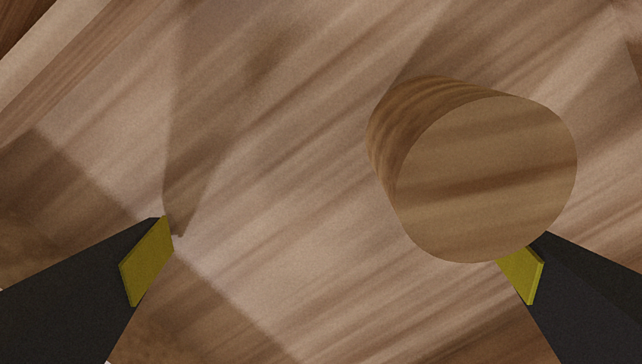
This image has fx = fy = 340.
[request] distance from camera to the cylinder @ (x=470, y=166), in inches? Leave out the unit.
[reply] 2.5
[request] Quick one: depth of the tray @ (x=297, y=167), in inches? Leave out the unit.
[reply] 3.9
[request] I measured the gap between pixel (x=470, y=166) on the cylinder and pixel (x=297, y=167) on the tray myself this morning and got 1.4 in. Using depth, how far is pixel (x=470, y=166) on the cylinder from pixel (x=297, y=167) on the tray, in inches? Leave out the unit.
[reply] 1.4
